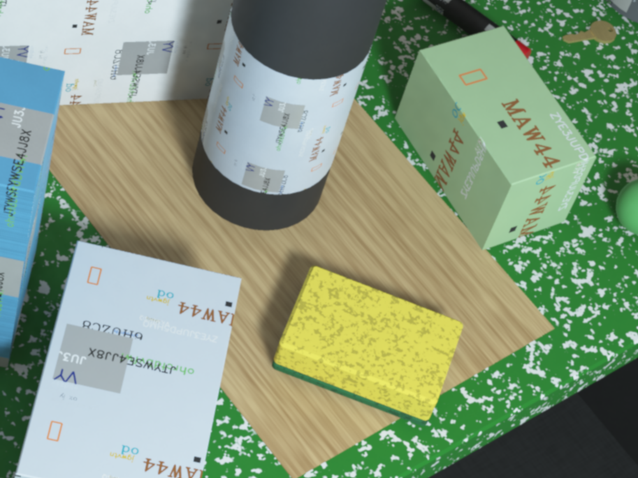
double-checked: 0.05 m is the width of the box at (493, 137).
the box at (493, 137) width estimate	0.05 m
